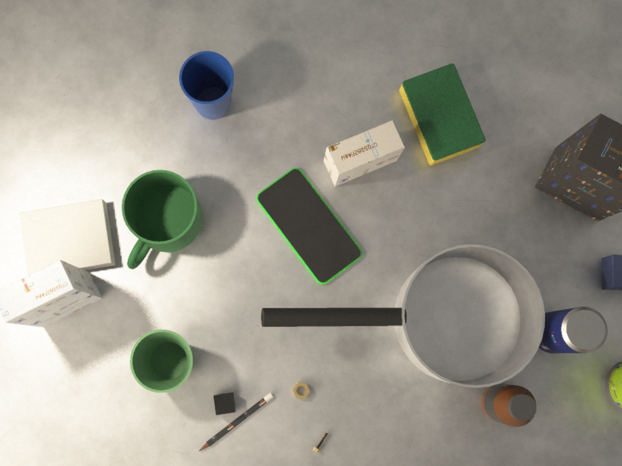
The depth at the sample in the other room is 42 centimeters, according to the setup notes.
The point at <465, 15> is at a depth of 125 centimeters.
